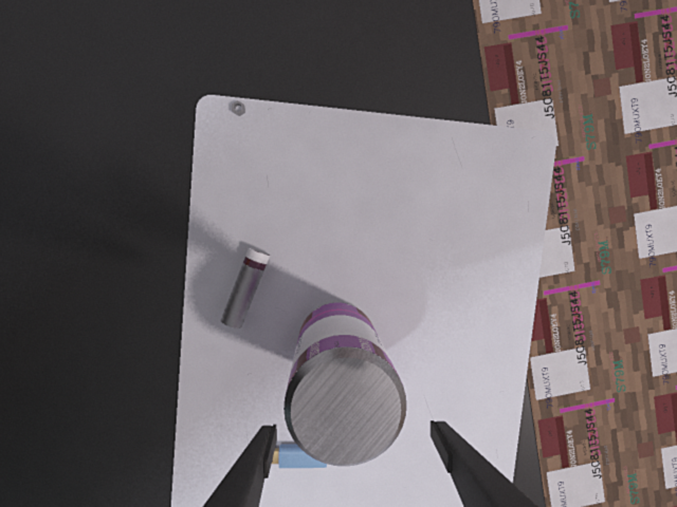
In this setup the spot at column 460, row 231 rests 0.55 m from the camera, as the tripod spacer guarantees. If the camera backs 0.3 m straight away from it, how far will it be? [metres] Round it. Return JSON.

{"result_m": 0.85}

